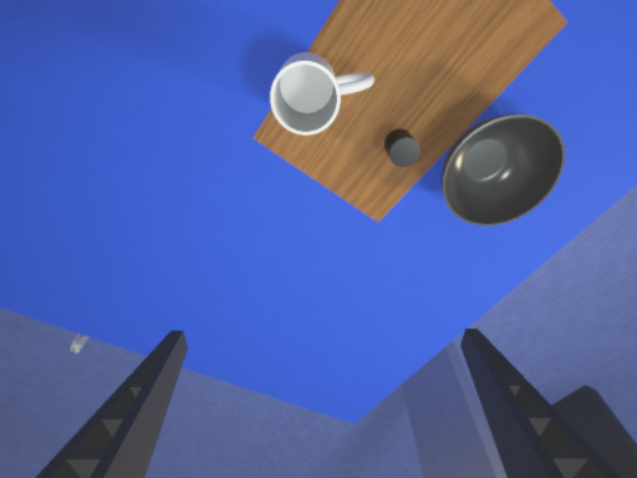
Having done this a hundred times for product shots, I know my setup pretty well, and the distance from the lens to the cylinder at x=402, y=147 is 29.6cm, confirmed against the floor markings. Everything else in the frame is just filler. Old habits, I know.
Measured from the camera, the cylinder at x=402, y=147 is 29.6cm away.
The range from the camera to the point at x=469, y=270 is 40.5cm.
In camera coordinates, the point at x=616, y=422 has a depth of 138.4cm.
